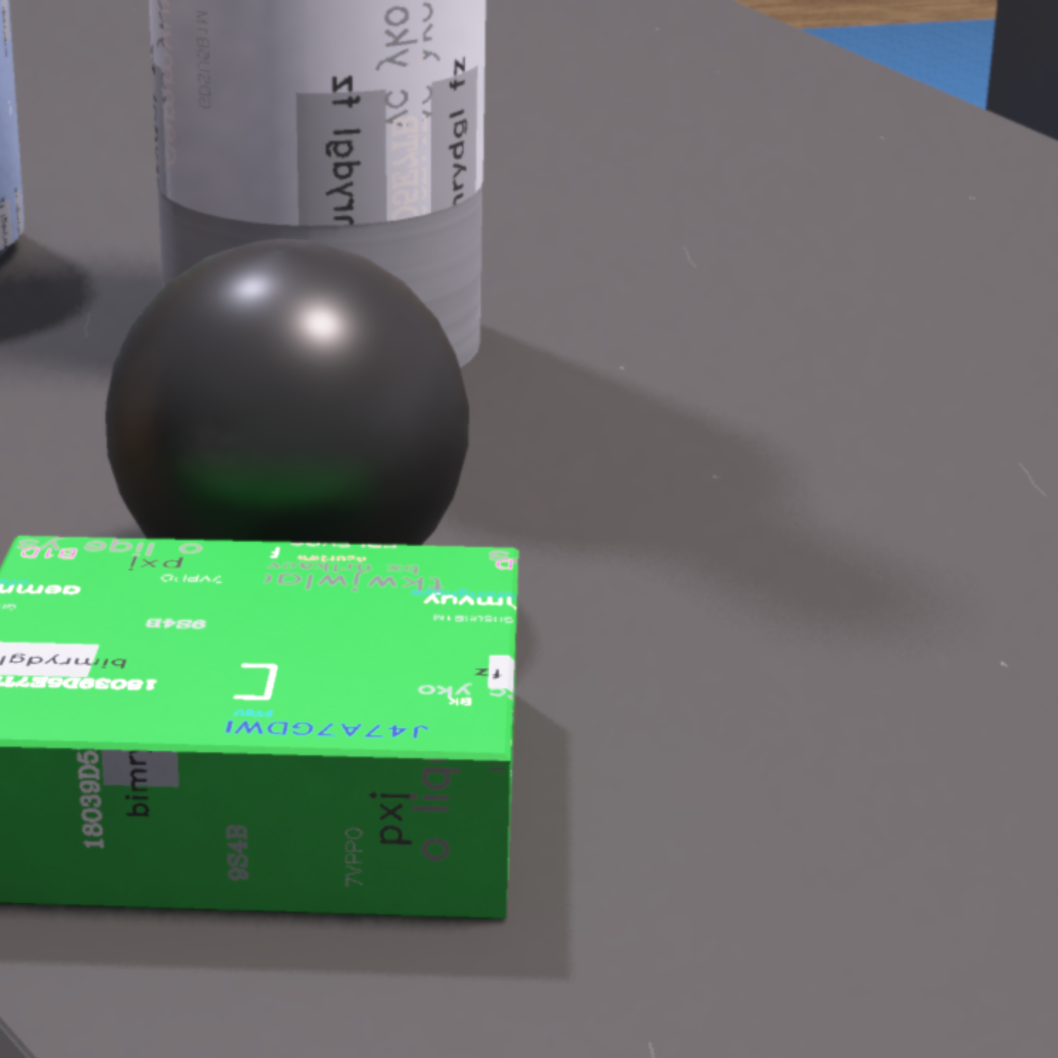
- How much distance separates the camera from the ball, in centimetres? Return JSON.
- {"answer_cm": 41.6}
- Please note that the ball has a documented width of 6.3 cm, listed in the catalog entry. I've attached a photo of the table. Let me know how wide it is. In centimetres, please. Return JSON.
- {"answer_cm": 6.3}
